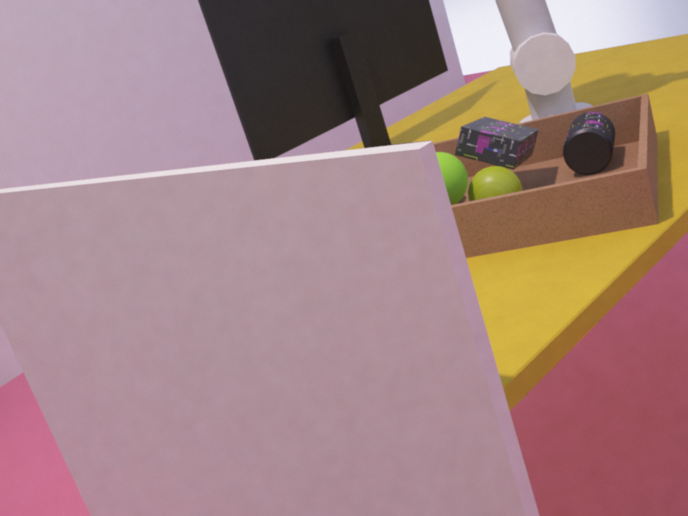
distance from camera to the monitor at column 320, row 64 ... 1797 mm
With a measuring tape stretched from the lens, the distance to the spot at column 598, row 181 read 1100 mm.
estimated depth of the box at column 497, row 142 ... 1269 mm
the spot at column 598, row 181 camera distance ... 1100 mm
